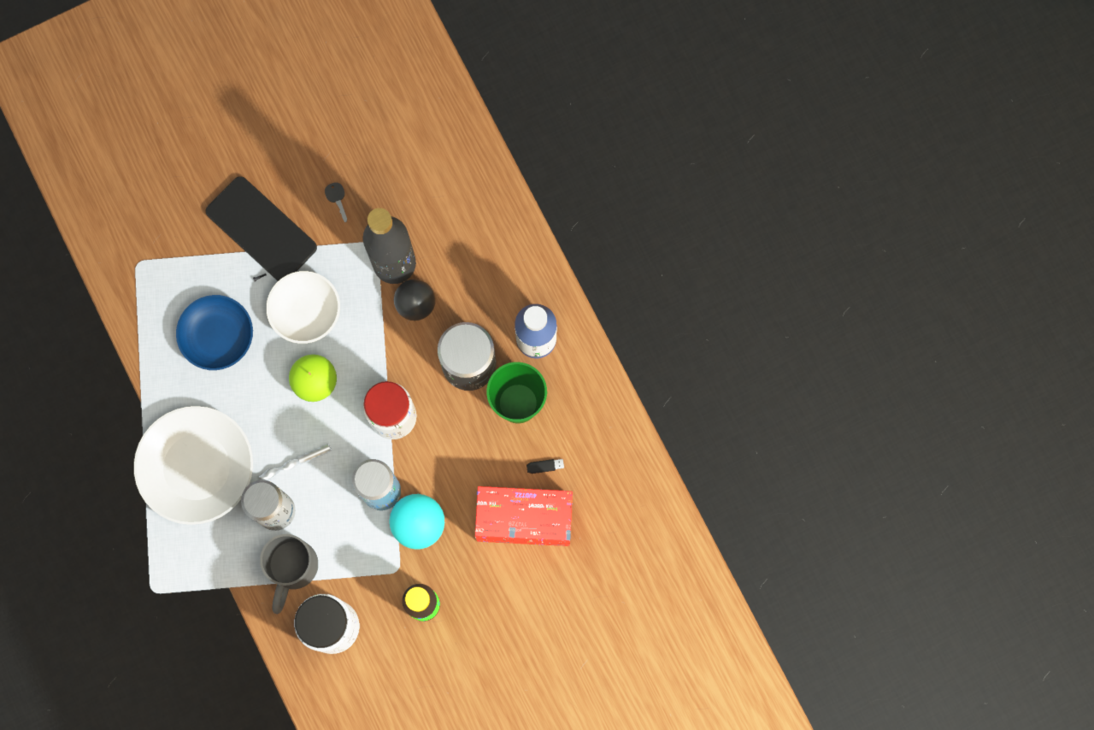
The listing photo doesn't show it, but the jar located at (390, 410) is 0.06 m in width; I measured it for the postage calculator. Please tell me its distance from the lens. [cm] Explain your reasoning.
Real size = 6.0 cm (your figure)
Edge pixels: (368, 420), (411, 399)
Size in pixels = √((411 − 368)² + (420 − 399)²) = 48 px
Focal length ≈ 1890 px
Distance from the camera = focal length × real size ÷ size in pixels = 1890 × 6.0 ÷ 48 = 236.2 cm
